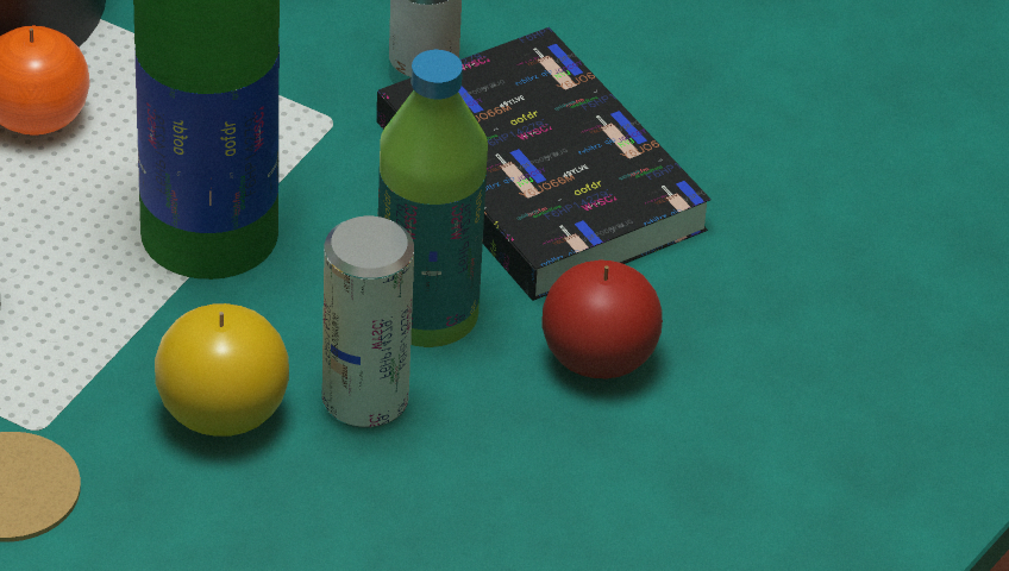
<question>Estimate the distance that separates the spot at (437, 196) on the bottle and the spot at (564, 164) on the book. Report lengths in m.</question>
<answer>0.19 m</answer>
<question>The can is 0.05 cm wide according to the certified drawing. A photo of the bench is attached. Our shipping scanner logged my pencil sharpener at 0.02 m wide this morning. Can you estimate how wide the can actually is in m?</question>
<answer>0.05 cm can't be right. It looks like about 0.05 m.</answer>
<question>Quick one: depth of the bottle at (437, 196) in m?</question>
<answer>2.3 m</answer>
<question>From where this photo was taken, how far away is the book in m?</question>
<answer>2.47 m</answer>
